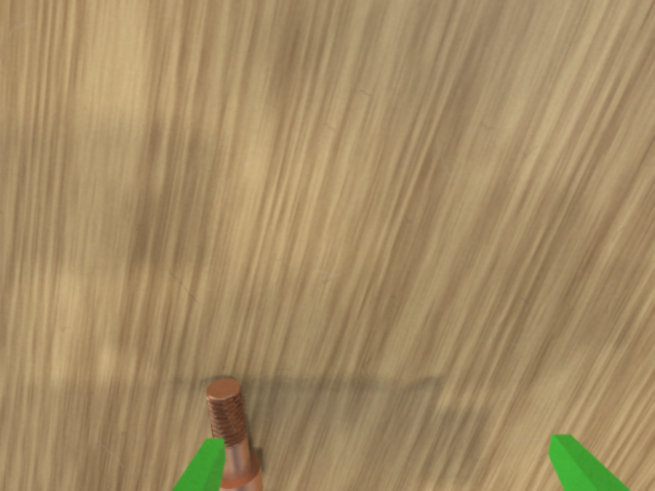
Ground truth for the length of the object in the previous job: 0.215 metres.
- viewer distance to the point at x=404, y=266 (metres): 0.129
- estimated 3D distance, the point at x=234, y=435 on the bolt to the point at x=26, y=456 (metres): 0.075
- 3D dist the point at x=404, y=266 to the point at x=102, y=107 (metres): 0.087
